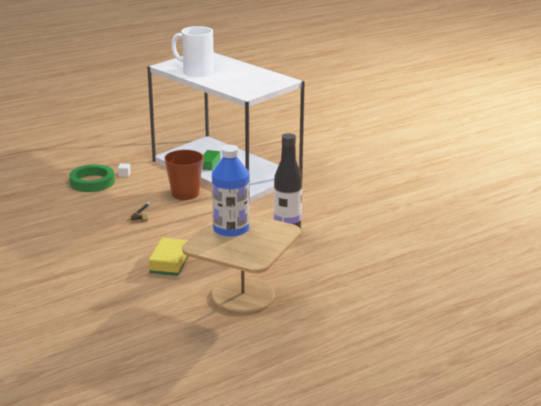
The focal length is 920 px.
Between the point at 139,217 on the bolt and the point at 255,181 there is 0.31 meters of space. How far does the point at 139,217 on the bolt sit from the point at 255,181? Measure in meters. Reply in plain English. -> Straight line: 0.31 meters.
